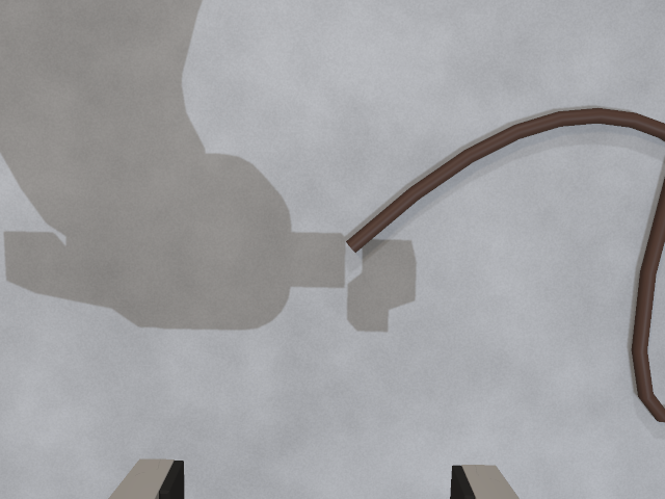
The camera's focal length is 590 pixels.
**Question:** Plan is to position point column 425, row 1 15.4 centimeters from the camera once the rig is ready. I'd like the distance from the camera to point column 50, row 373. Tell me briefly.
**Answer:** Estimated at 22.2 centimeters.

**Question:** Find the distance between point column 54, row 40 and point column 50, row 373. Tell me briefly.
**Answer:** About 12.2 centimeters.

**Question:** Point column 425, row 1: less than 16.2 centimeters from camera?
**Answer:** nope

